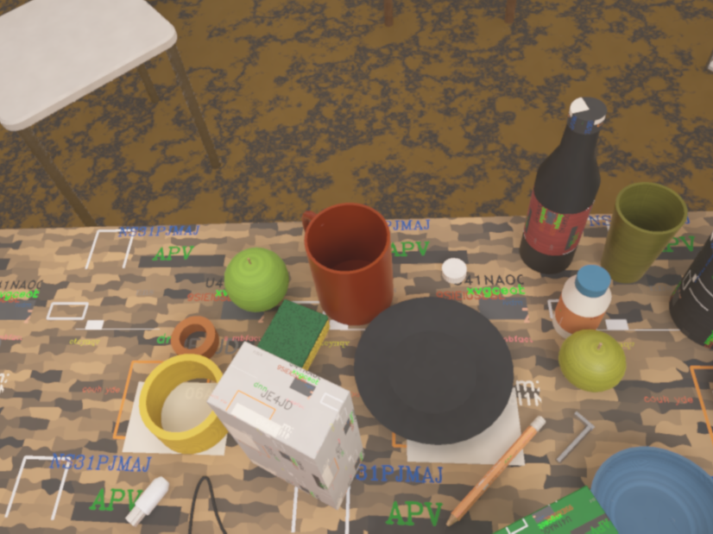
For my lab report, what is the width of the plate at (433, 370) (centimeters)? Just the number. 16.3
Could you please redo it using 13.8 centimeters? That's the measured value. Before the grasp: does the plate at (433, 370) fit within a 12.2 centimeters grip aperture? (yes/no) No.
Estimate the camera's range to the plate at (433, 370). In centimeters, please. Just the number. 56.7
